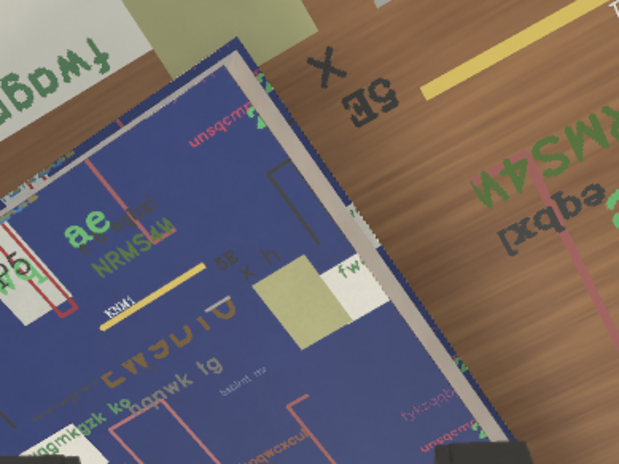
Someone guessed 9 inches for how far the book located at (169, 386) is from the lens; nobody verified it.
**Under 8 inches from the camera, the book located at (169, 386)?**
yes

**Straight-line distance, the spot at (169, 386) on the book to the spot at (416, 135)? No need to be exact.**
3 inches

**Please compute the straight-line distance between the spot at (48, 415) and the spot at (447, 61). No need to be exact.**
4 inches

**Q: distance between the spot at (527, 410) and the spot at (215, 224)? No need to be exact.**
4 inches

